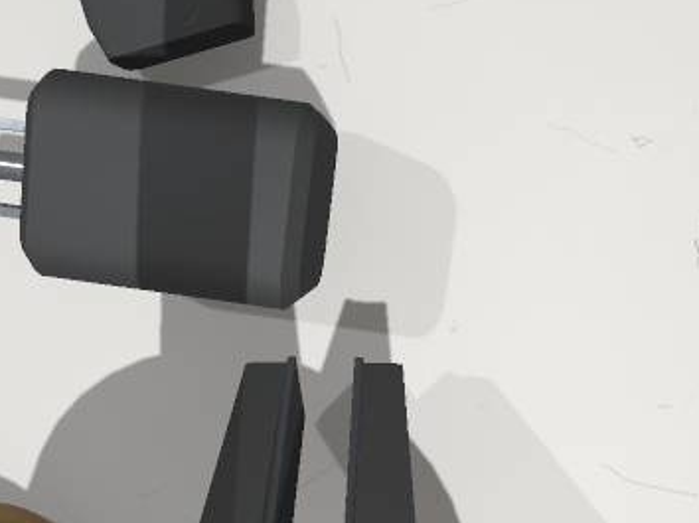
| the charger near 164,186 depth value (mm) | 97 |
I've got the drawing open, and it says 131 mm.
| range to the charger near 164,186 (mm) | 131 |
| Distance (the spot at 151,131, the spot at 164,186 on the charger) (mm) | 10 |
